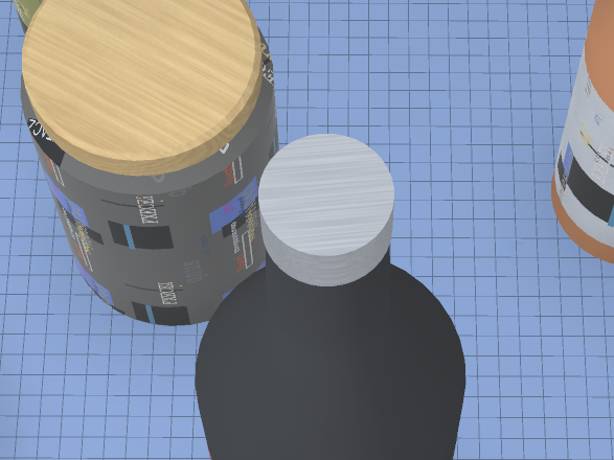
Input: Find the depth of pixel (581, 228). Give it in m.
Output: Pixel (581, 228) has a depth from the camera of 0.698 metres.
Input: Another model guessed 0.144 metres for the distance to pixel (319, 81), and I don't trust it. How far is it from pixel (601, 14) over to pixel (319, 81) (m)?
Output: Measured in 3D, the distance from pixel (601, 14) to pixel (319, 81) is 0.174 metres.
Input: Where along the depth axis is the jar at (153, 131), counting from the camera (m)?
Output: The range from the camera to the jar at (153, 131) is 0.574 metres.
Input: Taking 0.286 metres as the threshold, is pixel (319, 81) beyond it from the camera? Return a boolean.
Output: true
